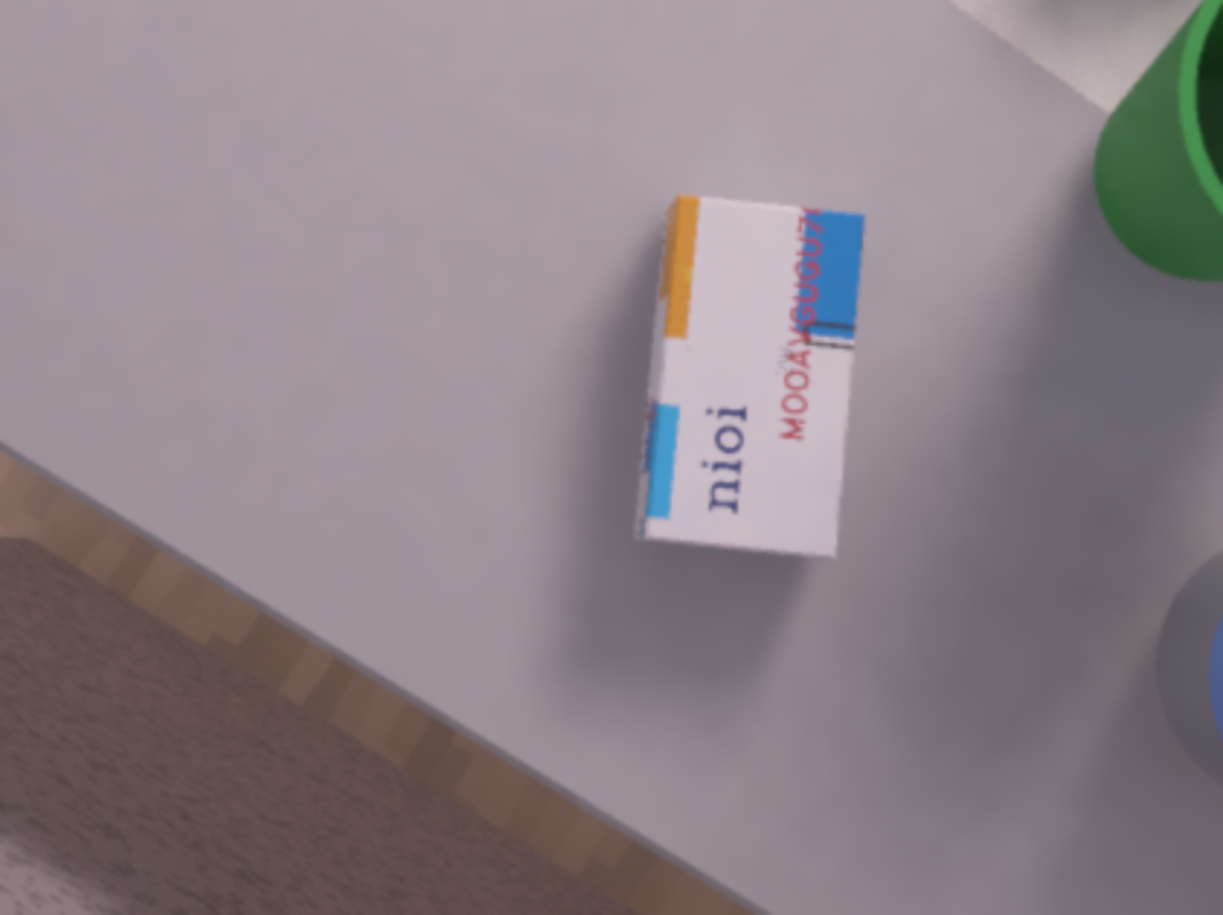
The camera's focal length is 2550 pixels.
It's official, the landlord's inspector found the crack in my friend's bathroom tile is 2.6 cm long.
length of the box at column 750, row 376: 7.3 cm.
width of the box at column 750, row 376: 4.2 cm.
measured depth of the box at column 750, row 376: 54.4 cm.
